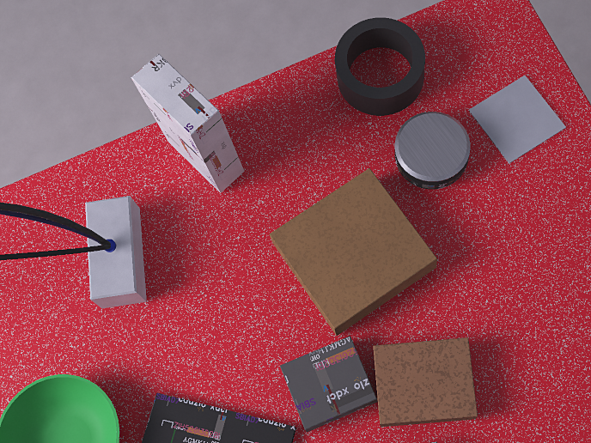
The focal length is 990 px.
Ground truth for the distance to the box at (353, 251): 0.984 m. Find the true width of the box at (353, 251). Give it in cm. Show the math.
Depth ≈ 98.4 cm (given)
Edge pixels: (301, 285), (403, 215)
Span in the image = √((403 - 301)² + (285 - 215)²) = 124 px
Actual span = depth · span in the image / focal length = 98.4 · 124 / 990 = 12.3 cm
